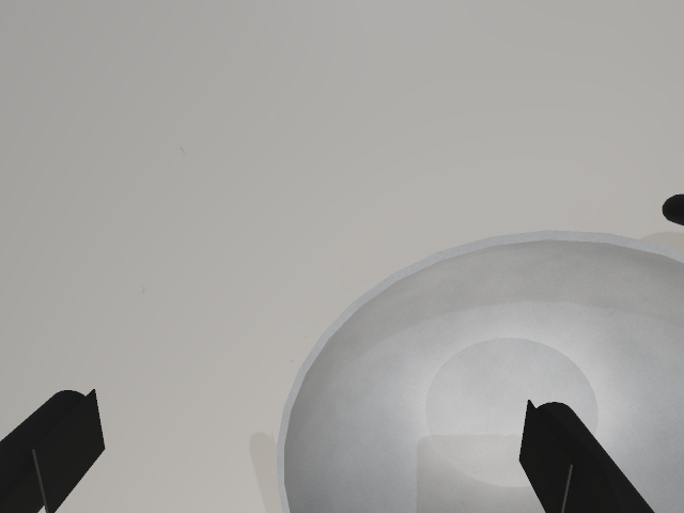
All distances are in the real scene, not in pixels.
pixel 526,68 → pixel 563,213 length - 63 millimetres
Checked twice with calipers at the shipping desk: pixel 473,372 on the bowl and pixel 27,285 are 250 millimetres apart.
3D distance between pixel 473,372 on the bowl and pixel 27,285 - 250 millimetres
